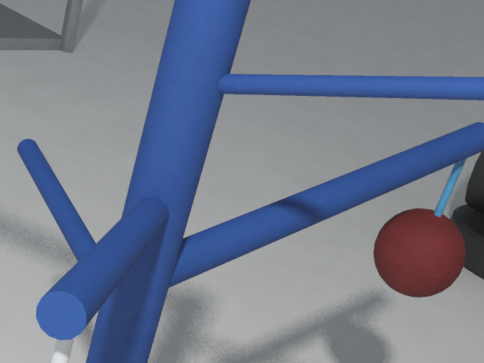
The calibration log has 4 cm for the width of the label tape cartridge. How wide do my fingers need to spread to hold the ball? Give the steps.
Distance ≈ 36.7 cm
Opposite edges: (378, 234), (460, 271)
Apparent size = sqrt((460 - 378)^2 + (271 - 234)^2) = 90 px
Focal length ≈ 840 px
Actual size = distance * apparent size / focal length = 36.7 * 90 / 840 = 3.9 cm
